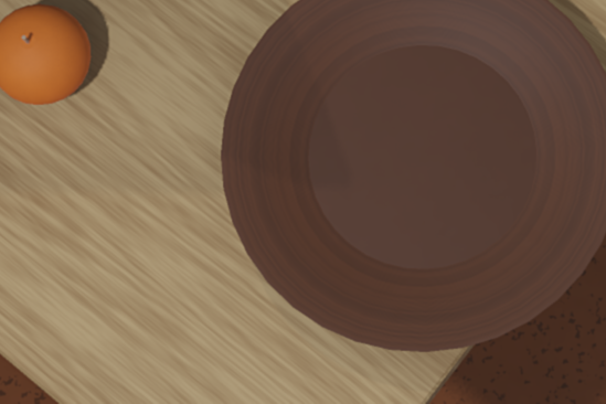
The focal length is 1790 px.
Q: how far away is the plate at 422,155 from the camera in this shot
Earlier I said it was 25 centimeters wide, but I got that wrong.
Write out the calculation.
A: True size ≈ 24.8 cm
Opposite edges: (281, 295), (562, 13)
Size in the image = sqrt((562 - 281)^2 + (295 - 13)^2) = 398 px
Depth = focal length * true size / size in the image = 1790 * 24.8 / 398 = 111.5 cm
